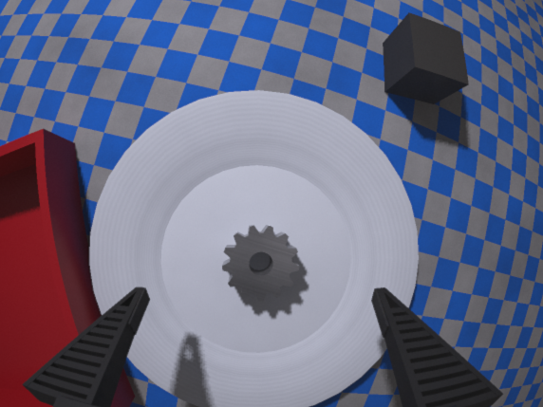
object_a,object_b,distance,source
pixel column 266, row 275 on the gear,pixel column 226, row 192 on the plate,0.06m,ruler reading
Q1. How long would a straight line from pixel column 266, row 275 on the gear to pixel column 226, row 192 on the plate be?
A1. 0.06m.

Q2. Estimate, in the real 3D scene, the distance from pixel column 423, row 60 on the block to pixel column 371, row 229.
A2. Approx. 0.12m.

